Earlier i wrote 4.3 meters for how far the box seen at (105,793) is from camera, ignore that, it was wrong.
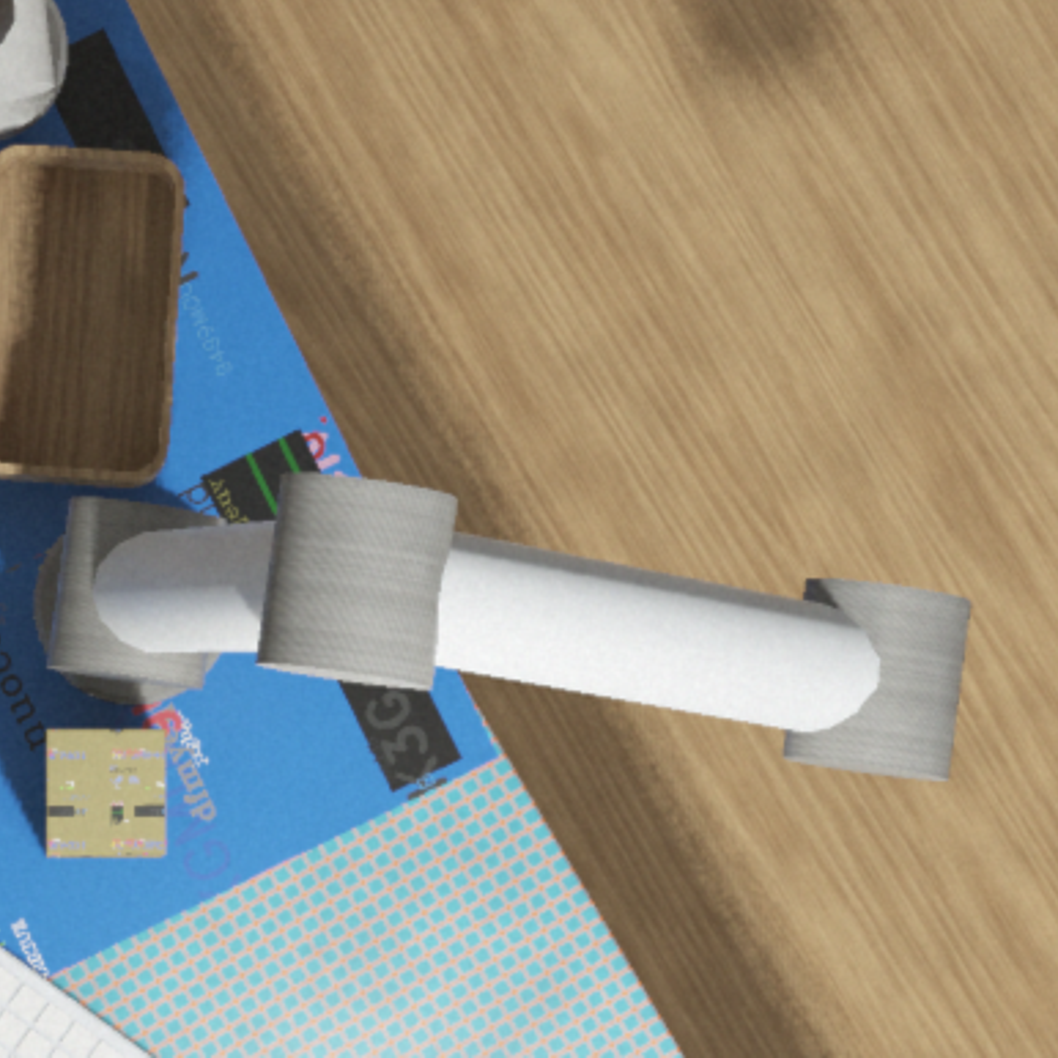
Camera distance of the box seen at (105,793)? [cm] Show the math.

Real size ≈ 6.5 cm
Edges: (47, 793), (163, 793)
Size in pixels = 163 - 47 = 116 px
Focal length ≈ 5840 px
Depth = focal length * real size / size in pixels = 5840 * 6.5 / 116 = 327.2 cm
